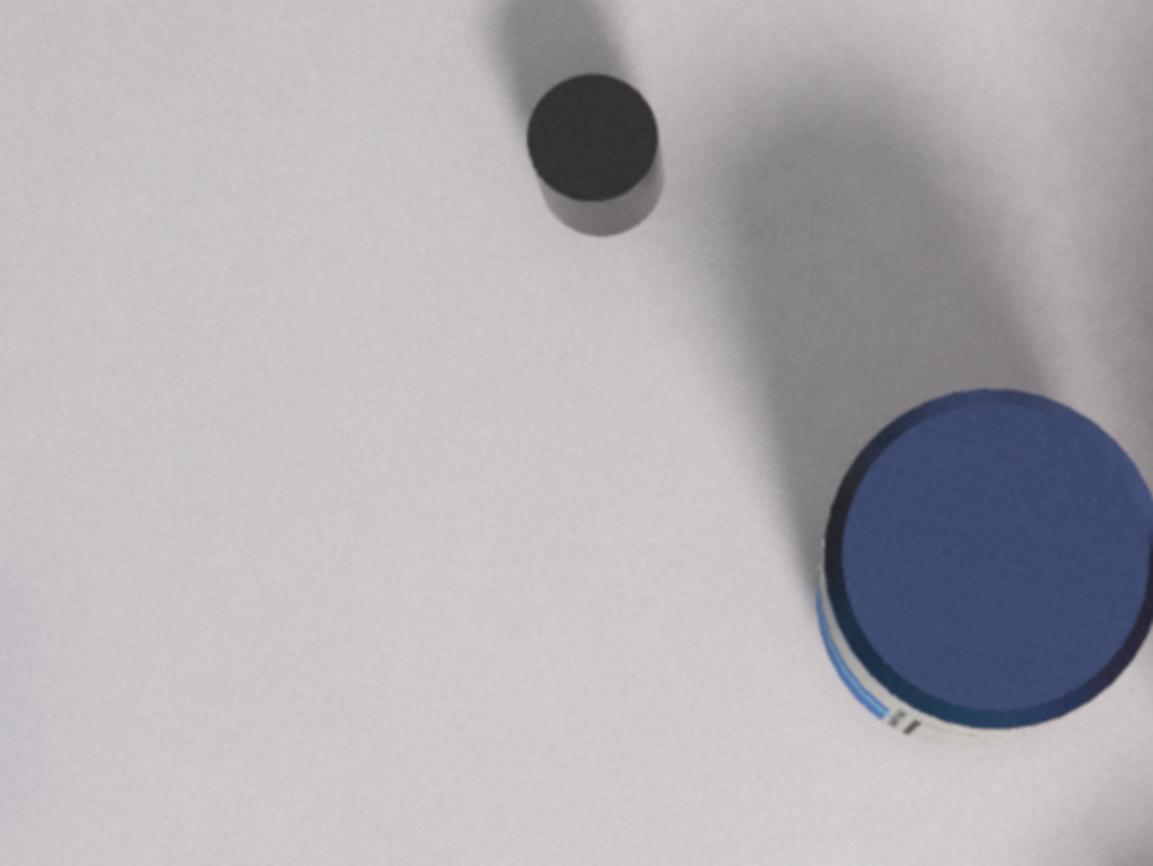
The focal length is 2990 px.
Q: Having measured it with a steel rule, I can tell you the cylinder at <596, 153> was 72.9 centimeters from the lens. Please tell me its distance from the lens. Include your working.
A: Distance from the camera ≈ 72.9 cm (from the question)
No estimate is needed, so the answer is 72.9 cm.
